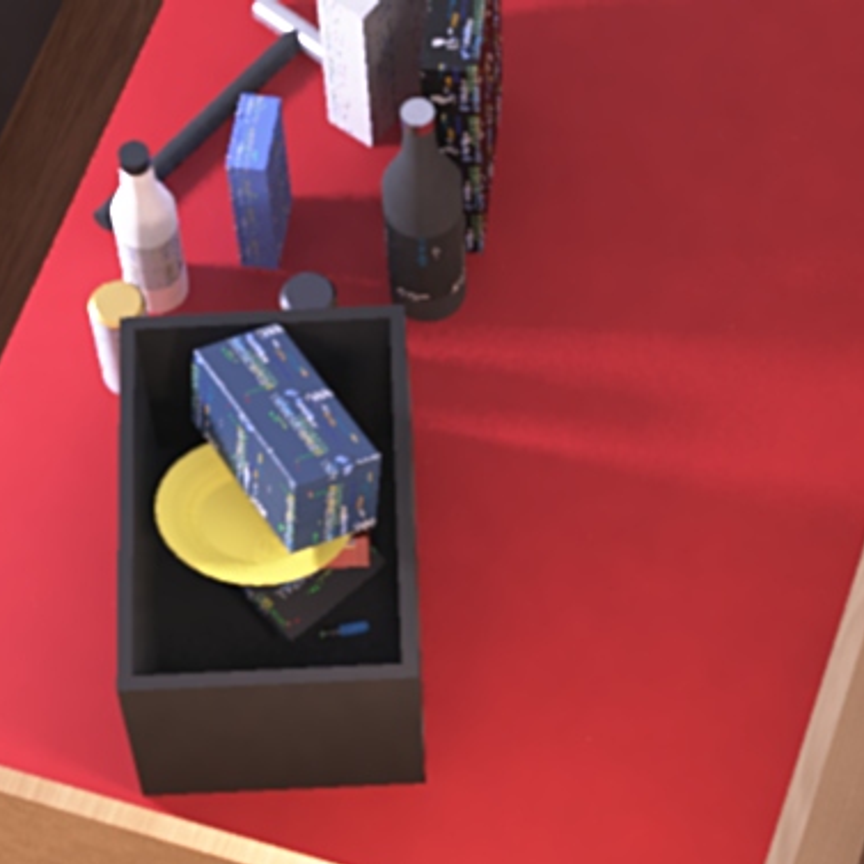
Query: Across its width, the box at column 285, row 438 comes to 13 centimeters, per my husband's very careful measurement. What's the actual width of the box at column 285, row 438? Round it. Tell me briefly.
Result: 13 centimeters
